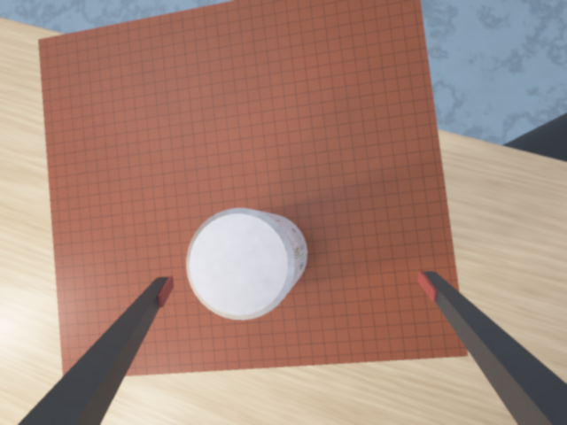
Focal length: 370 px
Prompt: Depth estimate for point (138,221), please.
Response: Looks like 374 millimetres.

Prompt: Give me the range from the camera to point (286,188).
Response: Maybe 354 millimetres.

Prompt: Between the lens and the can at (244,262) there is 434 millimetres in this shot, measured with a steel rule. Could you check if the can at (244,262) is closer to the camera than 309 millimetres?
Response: No.

